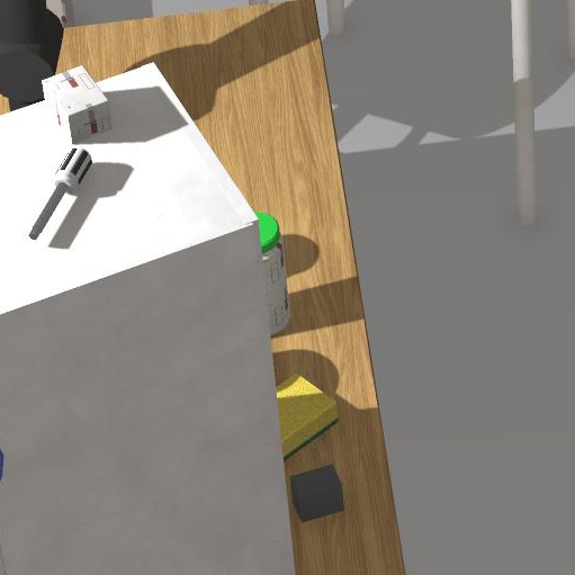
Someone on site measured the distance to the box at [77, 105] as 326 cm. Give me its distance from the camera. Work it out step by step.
Distance = 326.0 cm (as stated)
There's nothing to calculate: the depth is 326.0 cm.
